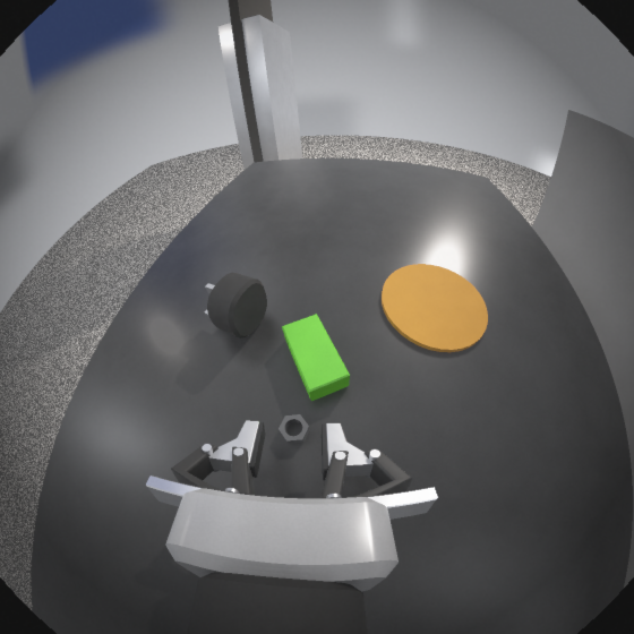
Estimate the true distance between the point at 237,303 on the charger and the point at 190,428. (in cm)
Roughly 9.3 cm.
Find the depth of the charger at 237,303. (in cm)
Roughly 16.6 cm.
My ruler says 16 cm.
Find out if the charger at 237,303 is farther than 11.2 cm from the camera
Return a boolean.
True
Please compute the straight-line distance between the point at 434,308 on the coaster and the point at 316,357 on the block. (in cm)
Roughly 10.5 cm.
